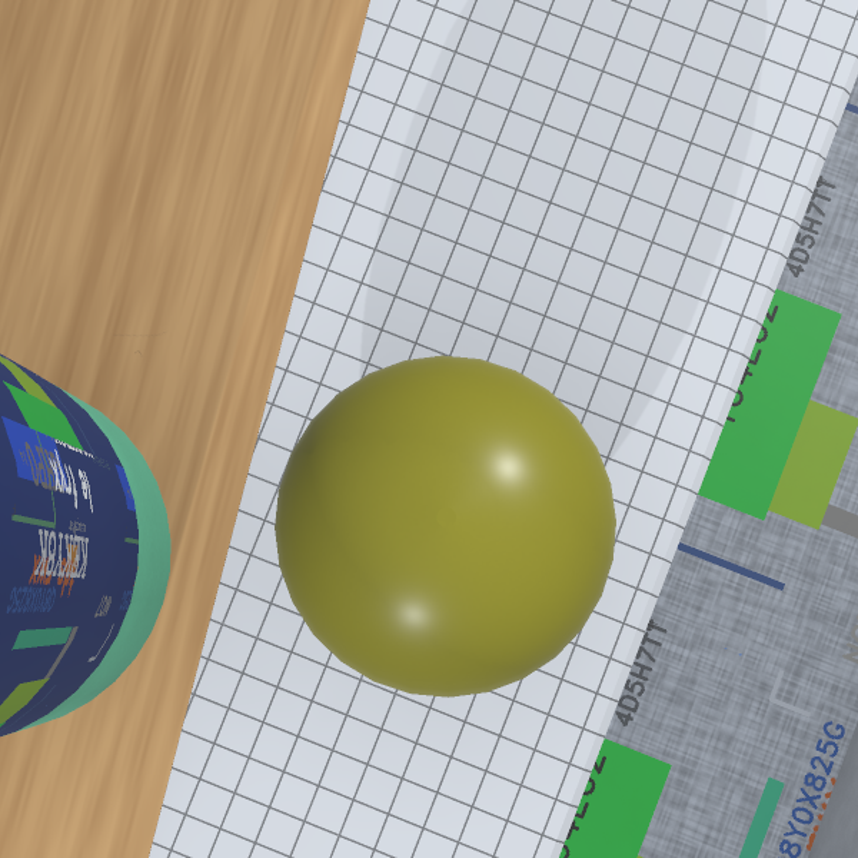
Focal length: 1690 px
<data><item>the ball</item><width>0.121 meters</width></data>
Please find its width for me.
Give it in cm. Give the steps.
Physical size = 12.1 cm, as given
So the width is 12.1 cm.
